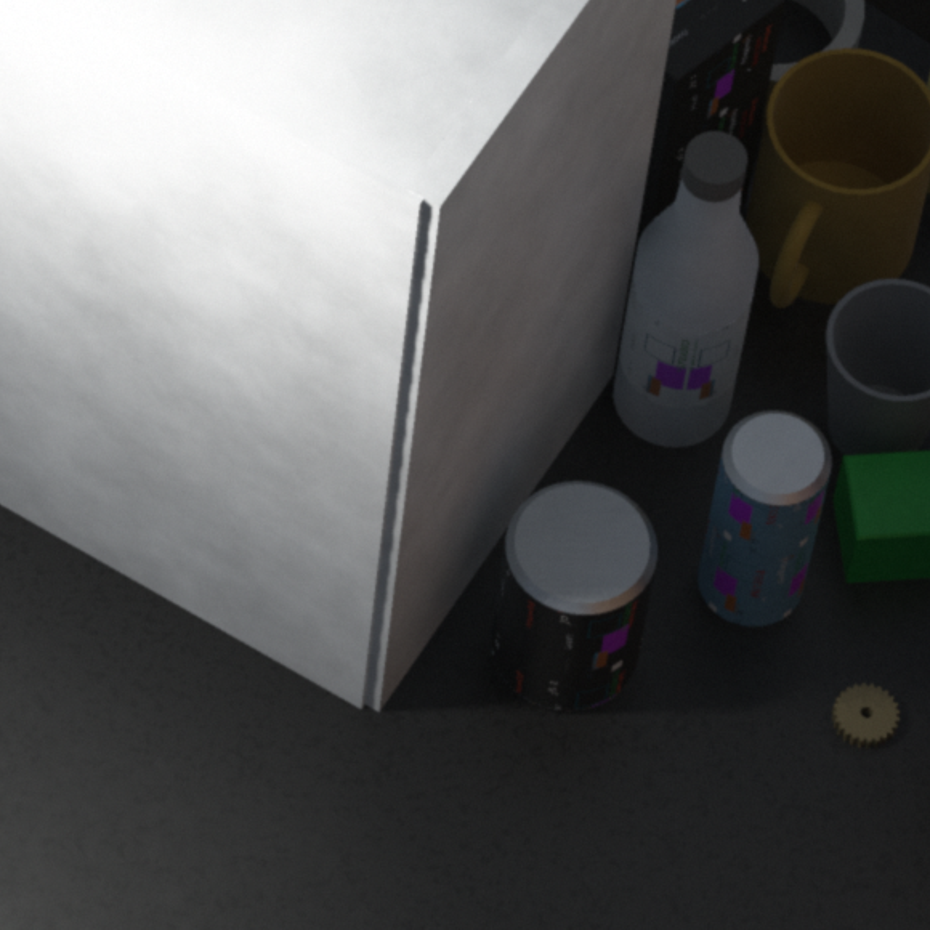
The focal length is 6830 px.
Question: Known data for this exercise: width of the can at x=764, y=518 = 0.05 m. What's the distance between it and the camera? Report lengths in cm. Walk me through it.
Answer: Actual size ≈ 5.0 cm (given)
Edge pixels: (710, 508), (814, 529)
Size in the image = √((814 - 710)² + (529 - 508)²) = 106 px
Distance = focal length × actual size / size in the image = 6830 × 5.0 / 106 = 322.2 cm
